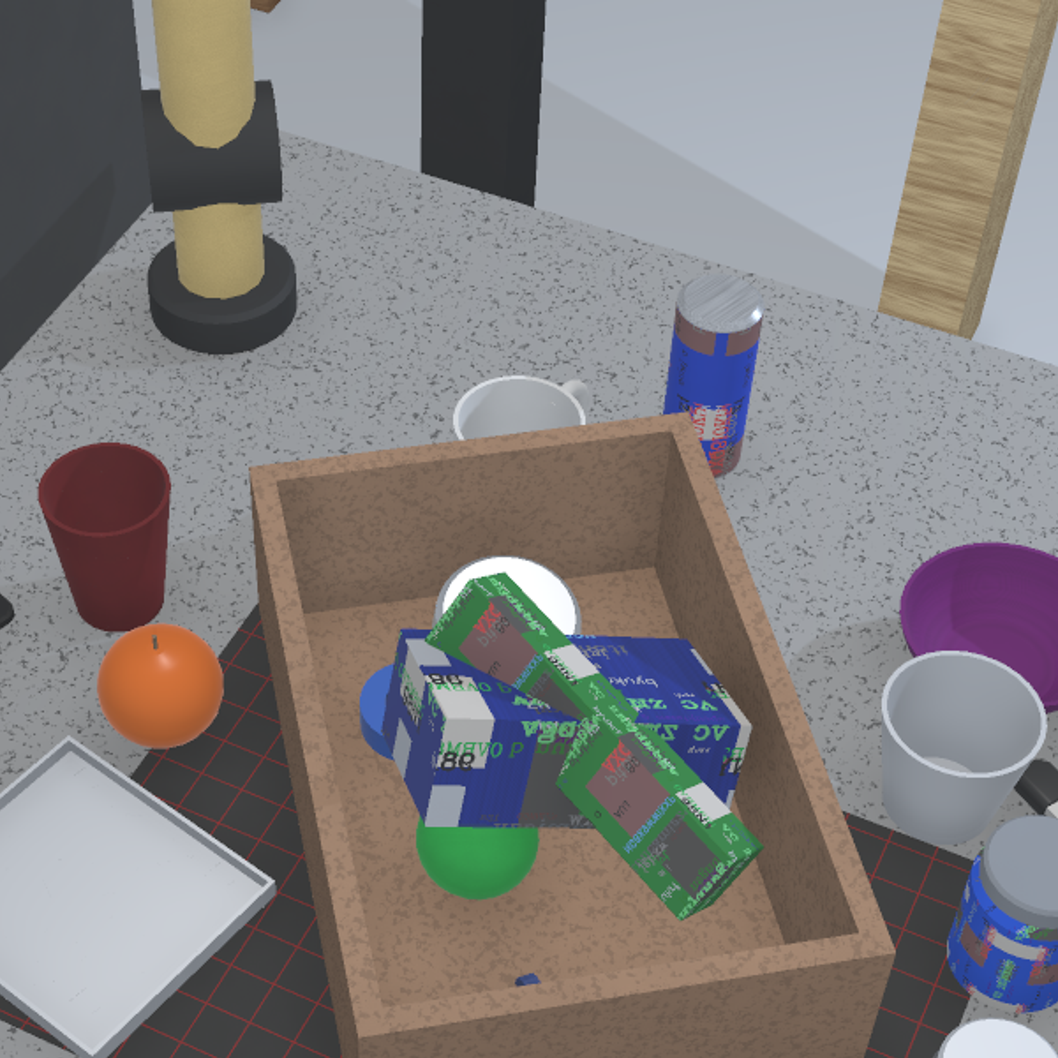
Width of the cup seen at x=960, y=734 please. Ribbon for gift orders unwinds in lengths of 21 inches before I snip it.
3.5 inches, roughly.
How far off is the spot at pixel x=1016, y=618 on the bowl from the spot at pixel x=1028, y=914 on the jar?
I'd say 11.4 inches.
